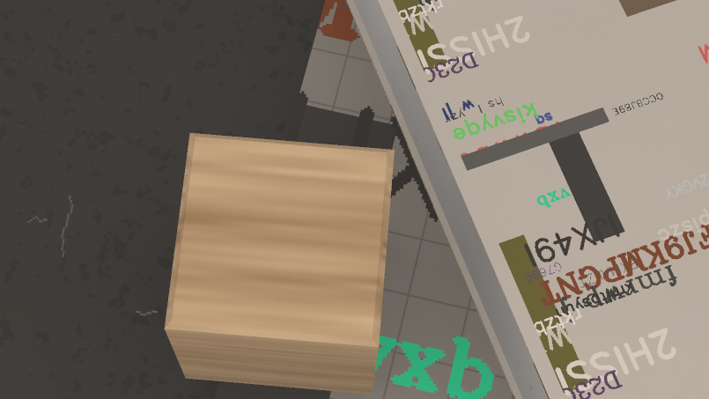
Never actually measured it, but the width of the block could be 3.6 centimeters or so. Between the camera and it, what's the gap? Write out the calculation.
Actual size ≈ 4.0 cm
Edges: (174, 254), (384, 272)
Size in pixels = √((384 - 174)² + (272 - 254)²) = 211 px
Focal length ≈ 1260 px
Depth = focal length · actual size / size in pixels = 1260 · 4.0 / 211 = 23.9 cm
